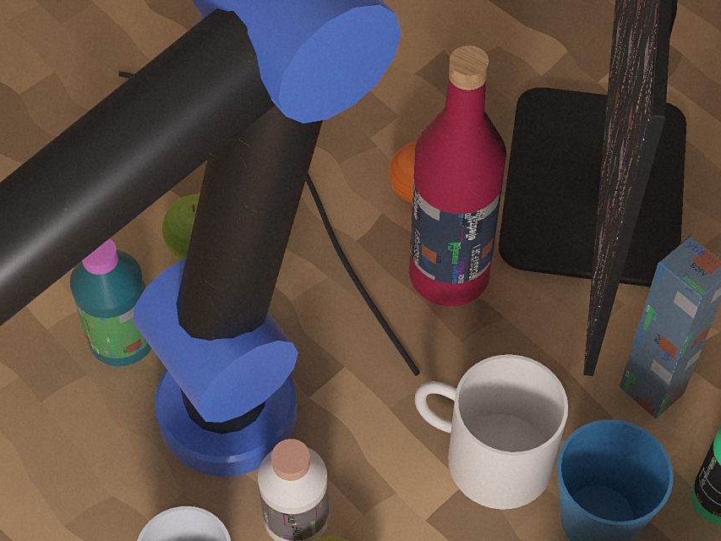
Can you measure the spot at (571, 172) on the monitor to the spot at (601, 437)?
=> 325 millimeters or so.
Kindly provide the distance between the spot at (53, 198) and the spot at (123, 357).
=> About 424 millimeters apart.
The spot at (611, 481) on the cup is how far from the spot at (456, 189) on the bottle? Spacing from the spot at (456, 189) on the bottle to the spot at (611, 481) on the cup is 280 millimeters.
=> Straight line: 280 millimeters.
